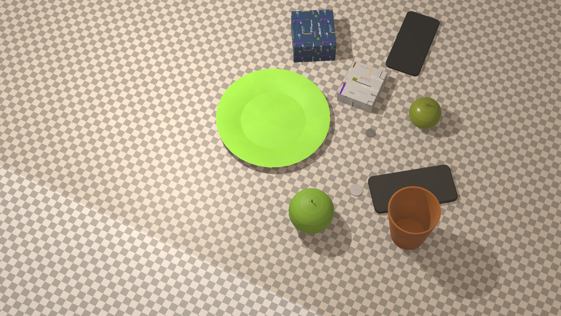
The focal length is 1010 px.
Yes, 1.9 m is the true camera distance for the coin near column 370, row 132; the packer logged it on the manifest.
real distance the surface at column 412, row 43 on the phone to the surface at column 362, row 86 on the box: 0.16 m
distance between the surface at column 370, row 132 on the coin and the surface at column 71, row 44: 0.62 m
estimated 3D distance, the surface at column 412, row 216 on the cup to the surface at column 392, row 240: 0.06 m
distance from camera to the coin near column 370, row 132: 1.9 m
